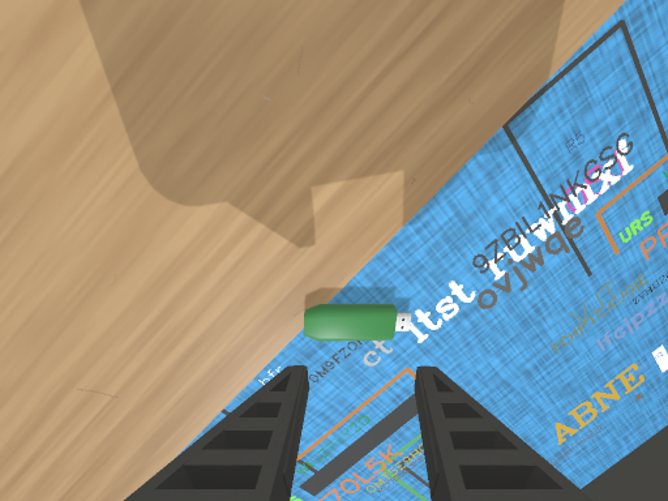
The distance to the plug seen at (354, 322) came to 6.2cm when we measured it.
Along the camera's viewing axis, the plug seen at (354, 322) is 6.2cm out.
